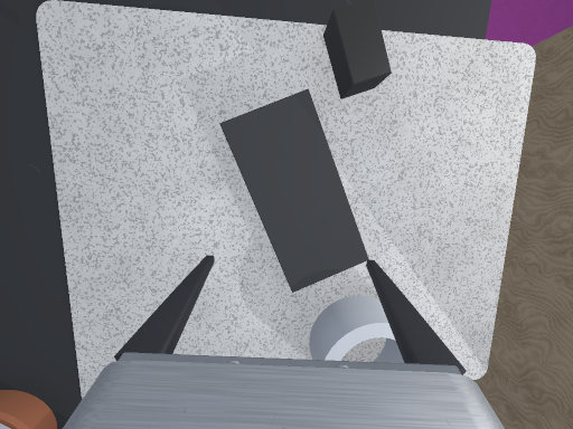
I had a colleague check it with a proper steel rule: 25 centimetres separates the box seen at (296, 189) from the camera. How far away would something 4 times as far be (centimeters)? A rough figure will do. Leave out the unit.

100

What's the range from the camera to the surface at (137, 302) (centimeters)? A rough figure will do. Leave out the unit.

28

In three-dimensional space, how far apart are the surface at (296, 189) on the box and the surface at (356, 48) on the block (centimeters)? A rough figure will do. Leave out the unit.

16

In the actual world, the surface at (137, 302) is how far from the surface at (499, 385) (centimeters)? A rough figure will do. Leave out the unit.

95

